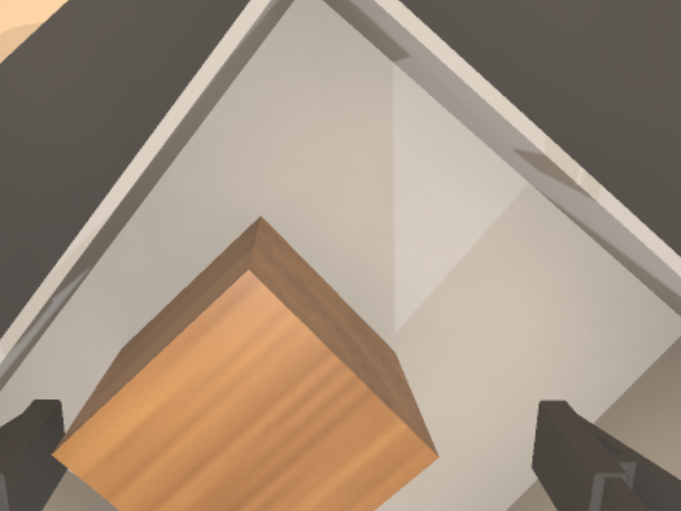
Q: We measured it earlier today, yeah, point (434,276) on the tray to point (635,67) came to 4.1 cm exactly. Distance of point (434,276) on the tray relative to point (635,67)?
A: 4.1 cm
